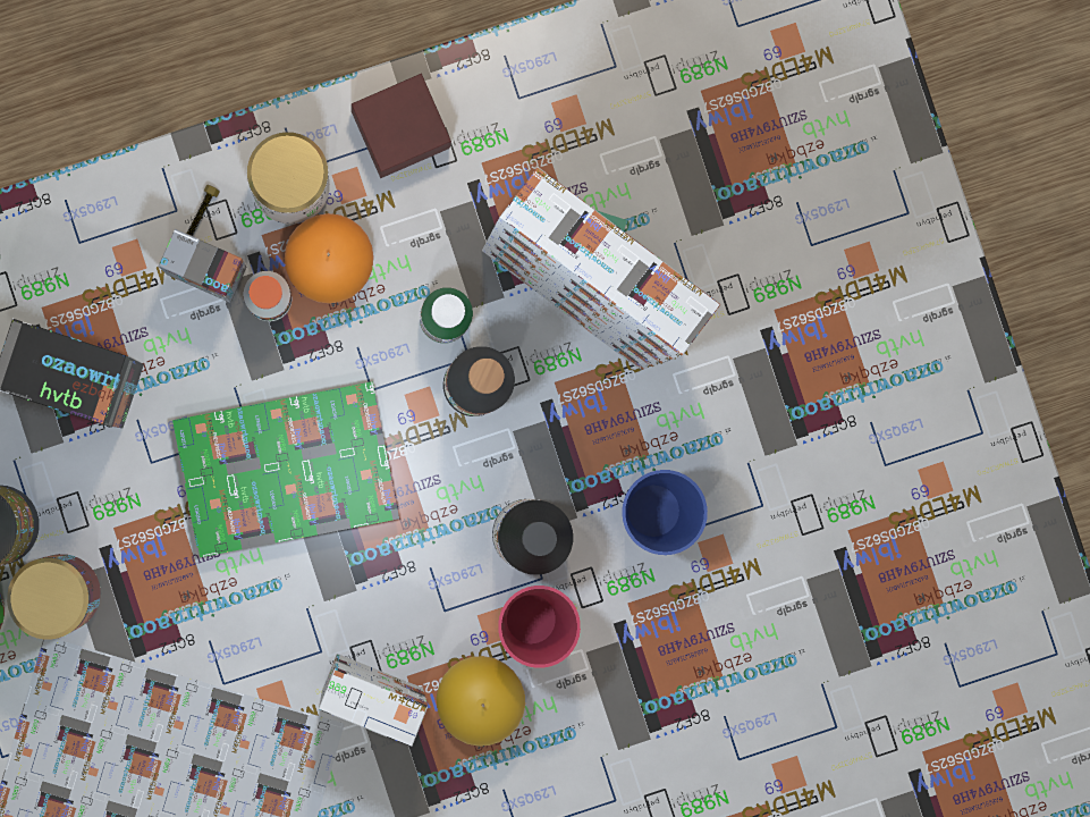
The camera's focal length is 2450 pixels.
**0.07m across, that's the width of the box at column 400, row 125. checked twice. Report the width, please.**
0.07m

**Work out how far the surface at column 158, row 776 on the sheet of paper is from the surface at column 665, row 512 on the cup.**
Around 0.51m

